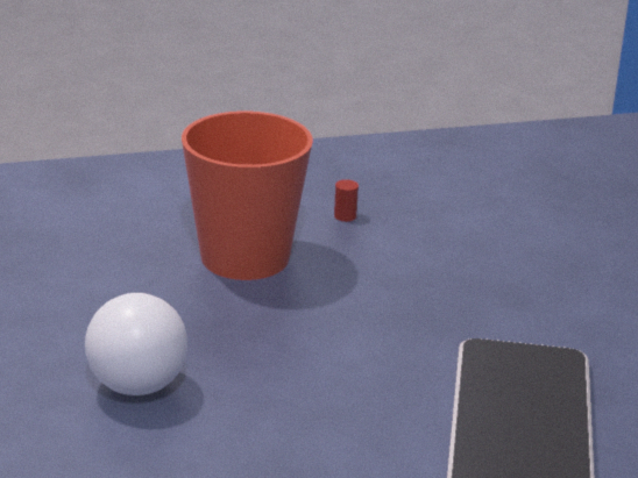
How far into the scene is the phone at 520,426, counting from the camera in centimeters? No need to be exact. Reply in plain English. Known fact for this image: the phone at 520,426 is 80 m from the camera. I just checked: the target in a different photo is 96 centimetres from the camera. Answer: 80 m can't be right. It looks like about 80 centimetres.
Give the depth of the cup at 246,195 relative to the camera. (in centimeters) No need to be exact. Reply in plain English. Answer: The cup at 246,195 sits about 90 centimetres away.
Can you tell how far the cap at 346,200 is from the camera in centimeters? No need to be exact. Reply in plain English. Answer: Maybe 101 centimetres.
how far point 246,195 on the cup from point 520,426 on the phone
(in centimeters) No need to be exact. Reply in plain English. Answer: Roughly 22 centimetres.
